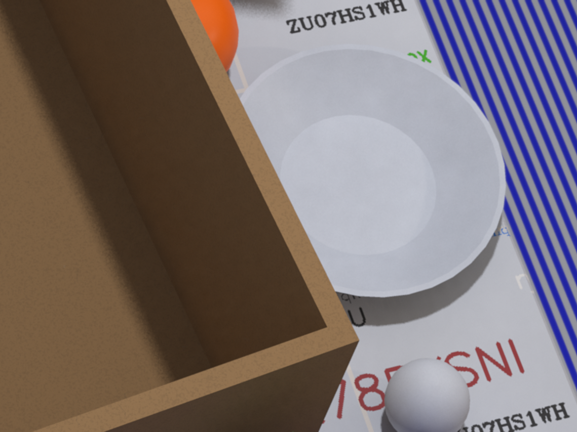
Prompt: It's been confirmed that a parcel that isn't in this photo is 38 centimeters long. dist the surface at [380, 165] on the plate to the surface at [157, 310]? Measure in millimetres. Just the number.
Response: 140

